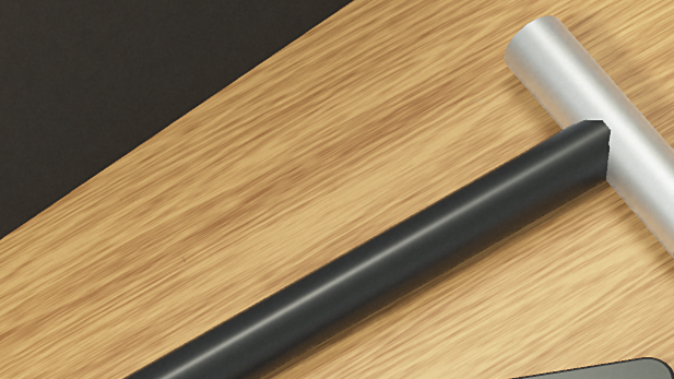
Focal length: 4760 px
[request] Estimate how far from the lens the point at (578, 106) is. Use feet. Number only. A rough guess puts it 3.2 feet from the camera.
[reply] 6
